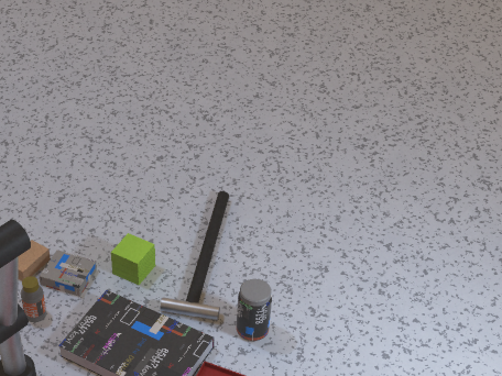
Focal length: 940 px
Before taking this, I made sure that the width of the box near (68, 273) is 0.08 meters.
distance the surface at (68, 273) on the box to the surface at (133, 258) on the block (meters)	0.11
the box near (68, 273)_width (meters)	0.08
